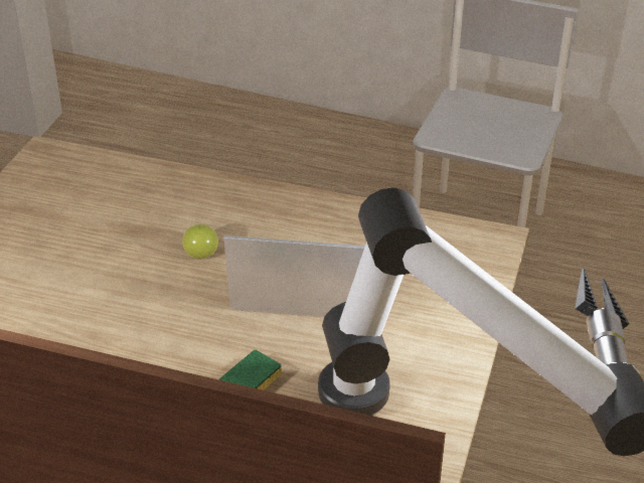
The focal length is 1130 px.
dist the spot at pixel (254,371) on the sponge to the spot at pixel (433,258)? 0.5 m
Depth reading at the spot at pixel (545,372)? 1.93 m
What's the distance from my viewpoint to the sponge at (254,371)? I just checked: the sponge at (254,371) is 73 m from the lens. About 2.26 m, going by the photo. Is 73 m a typo?
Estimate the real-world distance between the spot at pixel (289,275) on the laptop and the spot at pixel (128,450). 0.72 m
